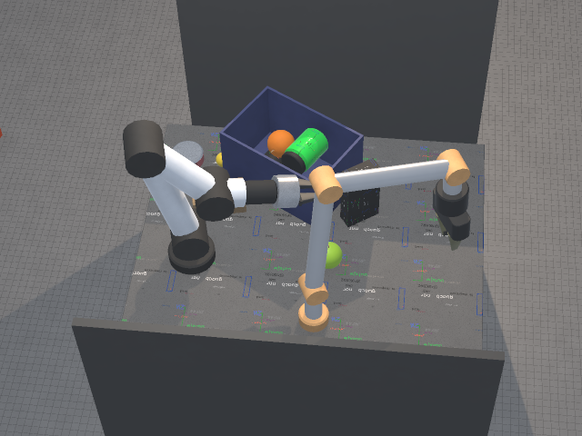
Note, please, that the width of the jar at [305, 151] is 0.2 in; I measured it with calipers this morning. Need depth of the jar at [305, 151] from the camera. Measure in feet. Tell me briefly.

9.7 ft or so.

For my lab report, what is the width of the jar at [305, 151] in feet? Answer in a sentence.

About 0.2 ft, going by the photo. Is 0.2 in a typo?

